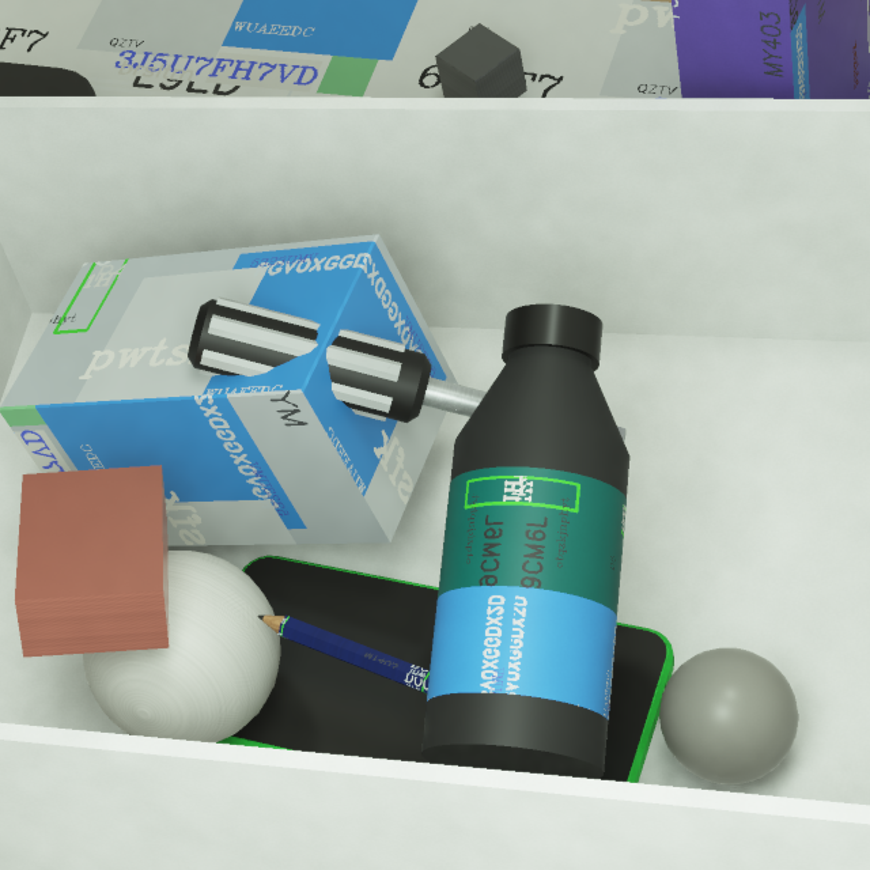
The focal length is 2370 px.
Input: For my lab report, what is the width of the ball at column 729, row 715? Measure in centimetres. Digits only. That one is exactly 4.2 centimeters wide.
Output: 4.2
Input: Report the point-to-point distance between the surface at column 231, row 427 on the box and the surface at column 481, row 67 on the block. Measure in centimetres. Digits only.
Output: 24.7
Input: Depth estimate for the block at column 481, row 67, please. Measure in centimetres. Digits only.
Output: 95.1
